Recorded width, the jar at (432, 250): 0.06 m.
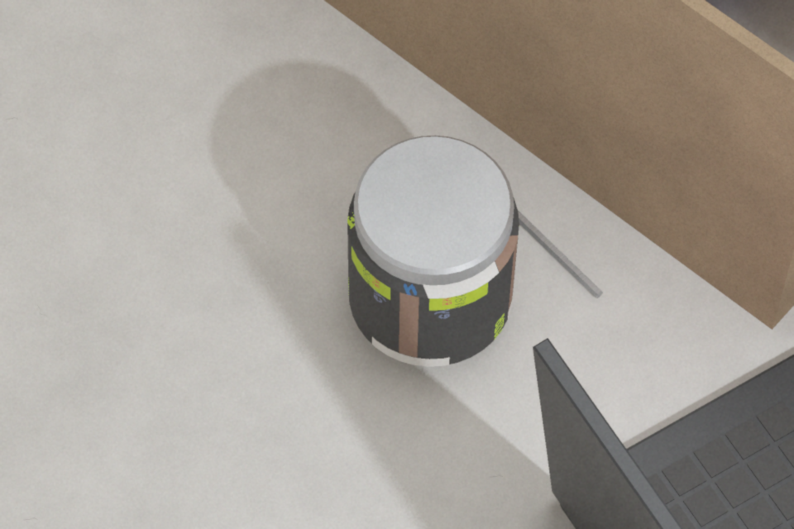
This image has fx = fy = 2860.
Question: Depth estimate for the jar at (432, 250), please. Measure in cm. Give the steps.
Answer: Physical size = 6.0 cm, as given
Opposite edges: (348, 251), (516, 251)
Apparent size = 516 - 348 = 168 px
Distance = focal length · physical size / apparent size = 2860 · 6.0 / 168 = 102.1 cm
